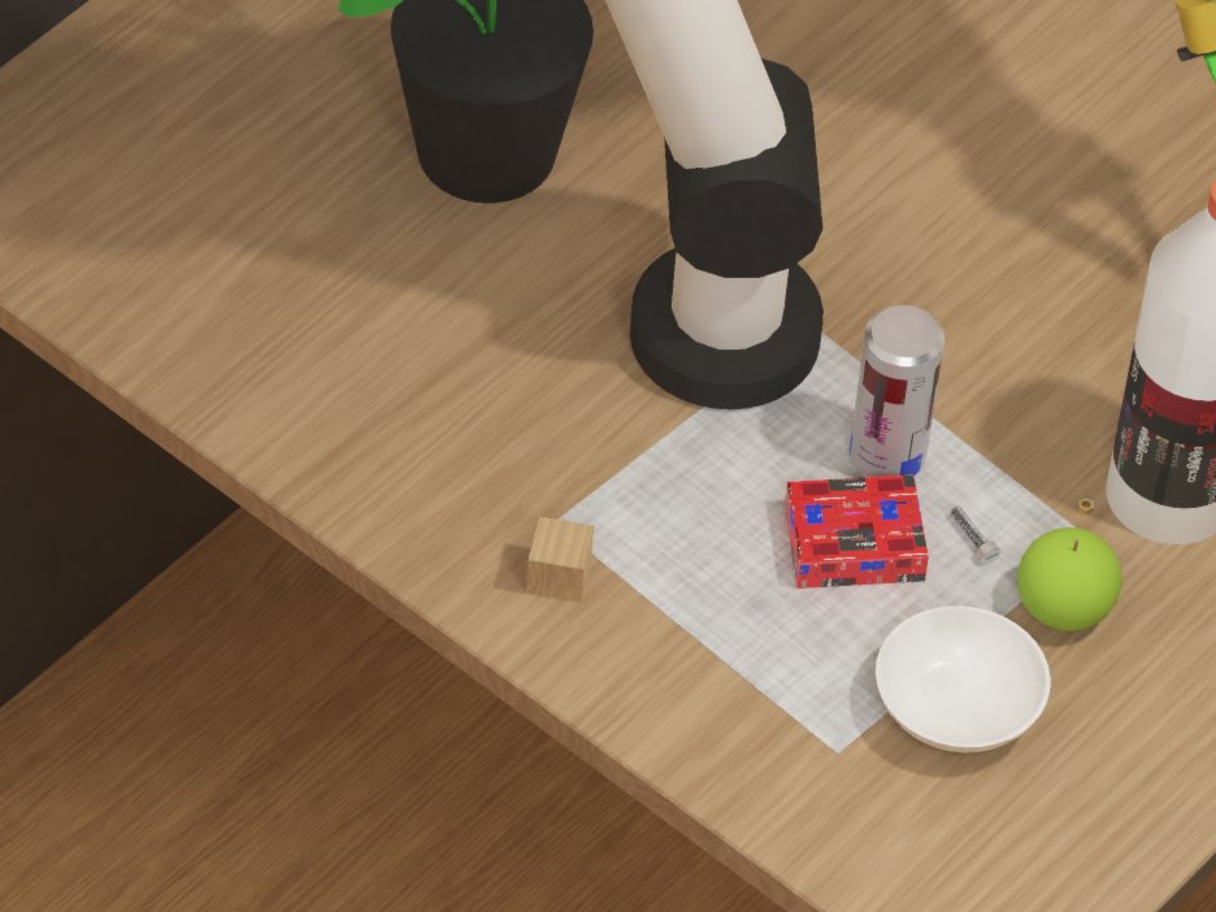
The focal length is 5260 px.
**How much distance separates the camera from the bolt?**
3.54 m

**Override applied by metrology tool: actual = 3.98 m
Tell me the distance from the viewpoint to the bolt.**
3.98 m

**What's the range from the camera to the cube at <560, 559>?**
3.93 m

